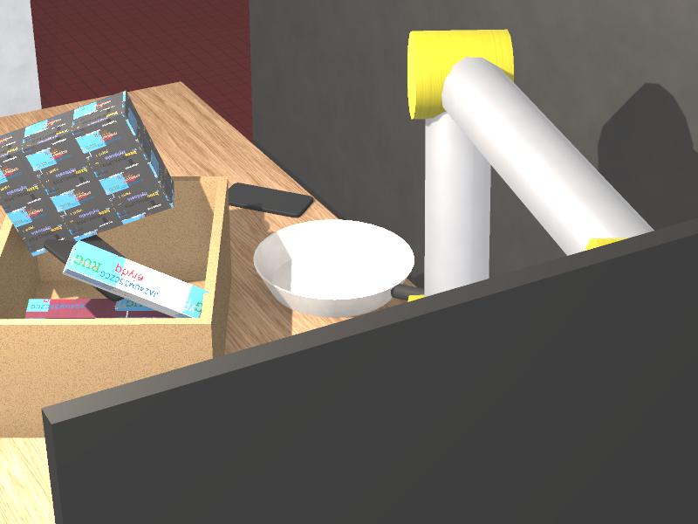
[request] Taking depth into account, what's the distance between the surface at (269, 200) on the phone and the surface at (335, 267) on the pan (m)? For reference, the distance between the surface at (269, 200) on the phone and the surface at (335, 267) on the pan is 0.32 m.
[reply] 0.32 m
